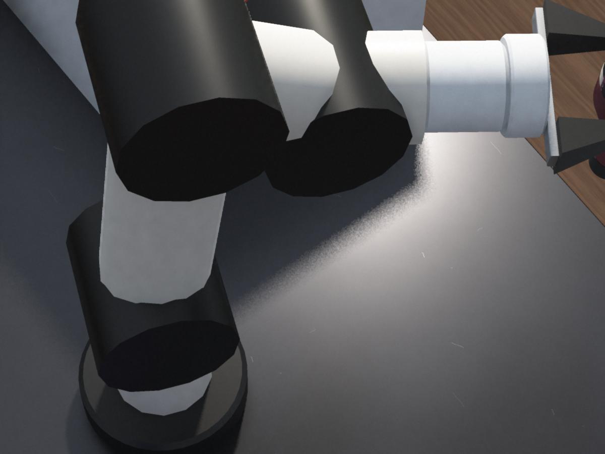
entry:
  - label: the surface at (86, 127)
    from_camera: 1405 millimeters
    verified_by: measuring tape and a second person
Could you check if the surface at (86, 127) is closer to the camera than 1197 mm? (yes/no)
no
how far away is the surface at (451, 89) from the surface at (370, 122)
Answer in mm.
62
